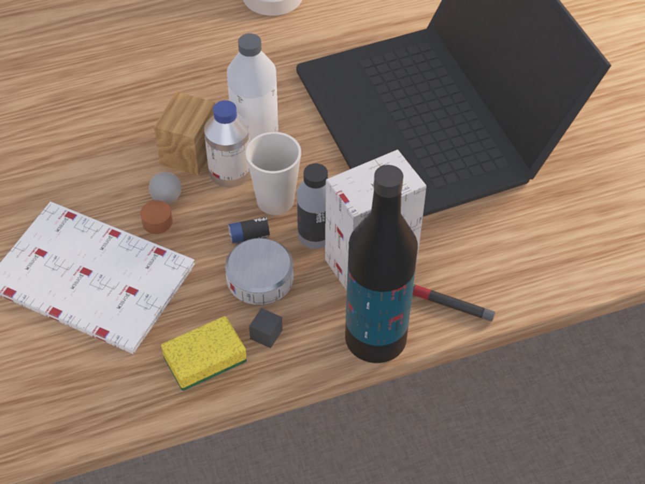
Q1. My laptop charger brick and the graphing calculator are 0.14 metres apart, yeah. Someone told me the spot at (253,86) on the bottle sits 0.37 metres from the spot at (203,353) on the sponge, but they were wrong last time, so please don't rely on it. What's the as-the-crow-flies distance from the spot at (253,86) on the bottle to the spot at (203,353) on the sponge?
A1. Roughly 0.36 metres.

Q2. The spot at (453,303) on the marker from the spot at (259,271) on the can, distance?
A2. Roughly 0.24 metres.

